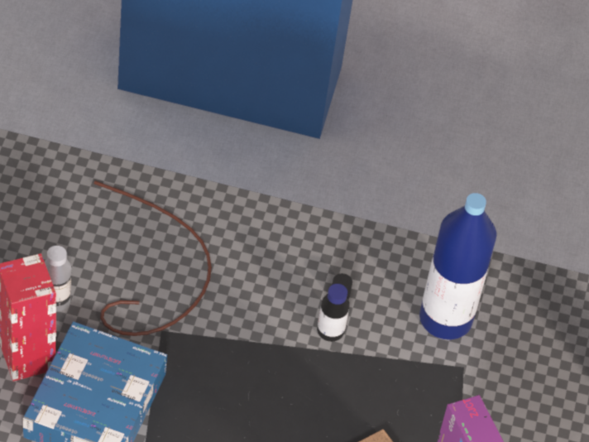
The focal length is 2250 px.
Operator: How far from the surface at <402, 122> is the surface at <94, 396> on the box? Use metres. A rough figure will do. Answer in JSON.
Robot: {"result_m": 1.7}
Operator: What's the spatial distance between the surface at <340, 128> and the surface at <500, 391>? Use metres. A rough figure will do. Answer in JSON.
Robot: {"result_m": 1.5}
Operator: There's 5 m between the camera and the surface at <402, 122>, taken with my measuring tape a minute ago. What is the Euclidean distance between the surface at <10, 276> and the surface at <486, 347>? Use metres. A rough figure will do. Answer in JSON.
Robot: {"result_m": 0.8}
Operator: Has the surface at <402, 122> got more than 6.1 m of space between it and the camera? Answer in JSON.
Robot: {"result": false}
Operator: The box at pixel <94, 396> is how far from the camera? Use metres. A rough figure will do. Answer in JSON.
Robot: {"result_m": 3.4}
